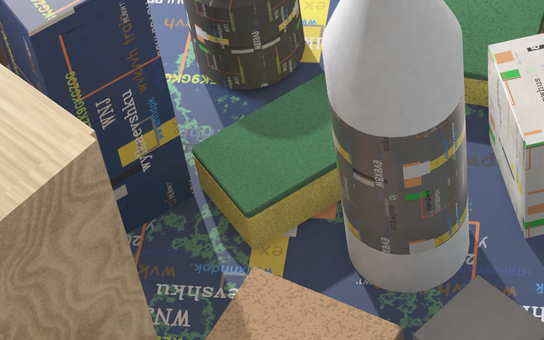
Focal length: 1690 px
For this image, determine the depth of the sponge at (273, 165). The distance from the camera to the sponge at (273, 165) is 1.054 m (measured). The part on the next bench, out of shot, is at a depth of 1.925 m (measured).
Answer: 1.054 m
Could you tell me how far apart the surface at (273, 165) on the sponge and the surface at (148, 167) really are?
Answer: 0.078 m
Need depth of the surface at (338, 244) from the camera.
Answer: 1.06 m
